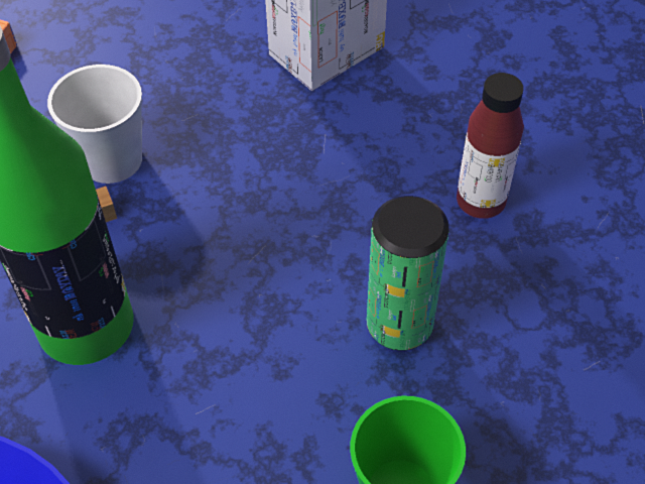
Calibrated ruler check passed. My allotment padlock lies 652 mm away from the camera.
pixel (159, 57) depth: 961 mm
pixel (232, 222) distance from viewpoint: 844 mm
